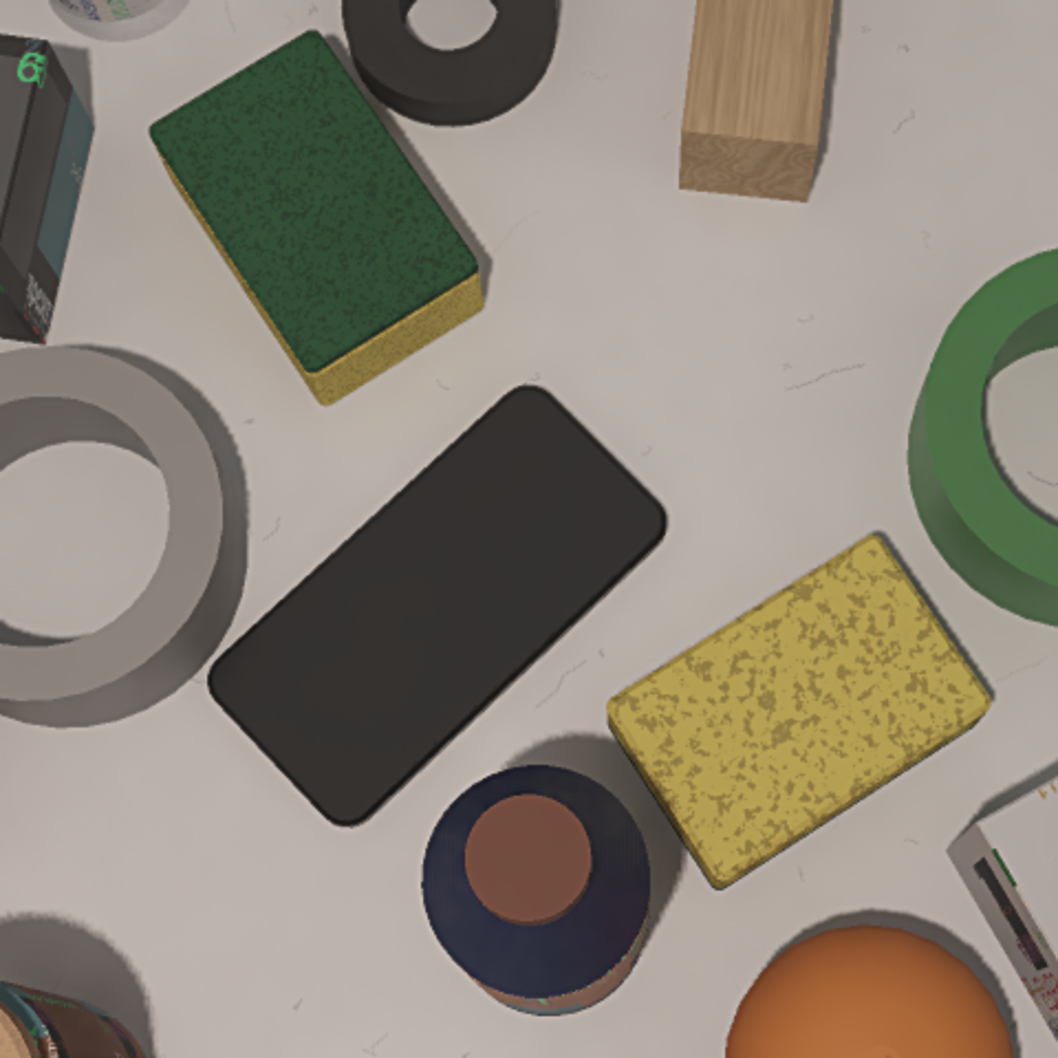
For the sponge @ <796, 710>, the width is 6.4 cm.
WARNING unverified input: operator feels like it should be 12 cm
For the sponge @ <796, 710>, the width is 6.4 cm.
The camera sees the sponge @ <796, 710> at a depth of 70.8 cm.
